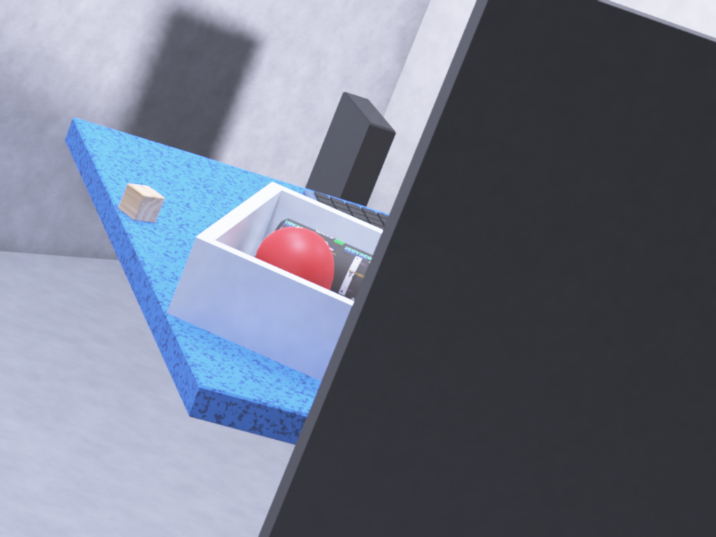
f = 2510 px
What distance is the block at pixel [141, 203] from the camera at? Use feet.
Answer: 8.1 feet
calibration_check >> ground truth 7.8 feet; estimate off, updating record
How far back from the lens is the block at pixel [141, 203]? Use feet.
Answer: 7.8 feet
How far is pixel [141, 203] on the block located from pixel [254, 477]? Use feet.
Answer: 6.7 feet
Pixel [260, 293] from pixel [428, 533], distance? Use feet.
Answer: 1.4 feet
